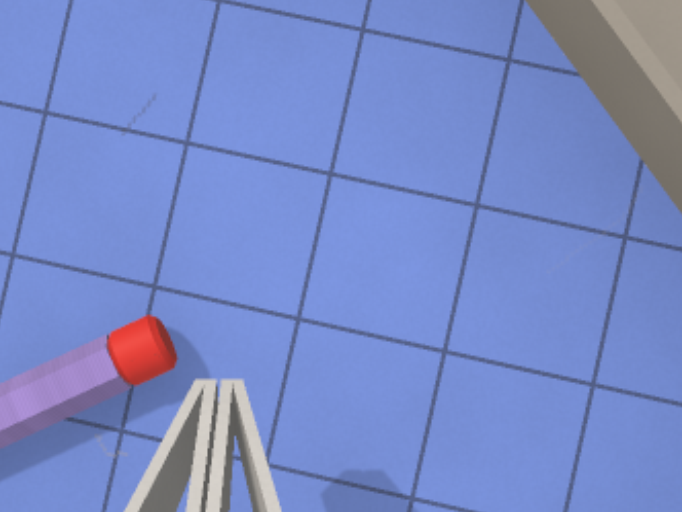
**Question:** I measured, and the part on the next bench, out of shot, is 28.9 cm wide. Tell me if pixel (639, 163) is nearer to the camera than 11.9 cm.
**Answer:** nope

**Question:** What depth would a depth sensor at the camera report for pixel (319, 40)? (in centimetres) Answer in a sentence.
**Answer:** It's roughly 15.3 cm from the lens.

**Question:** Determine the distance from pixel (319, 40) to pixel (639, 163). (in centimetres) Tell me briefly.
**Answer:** About 6 cm apart.

